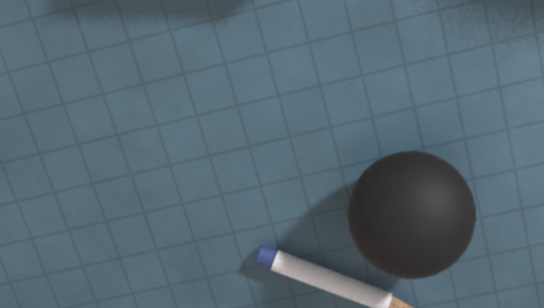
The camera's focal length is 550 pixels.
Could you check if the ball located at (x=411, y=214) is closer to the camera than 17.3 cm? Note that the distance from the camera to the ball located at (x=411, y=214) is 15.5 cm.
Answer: Yes
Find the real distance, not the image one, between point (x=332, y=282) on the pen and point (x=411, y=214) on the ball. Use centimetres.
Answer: 5.7 cm
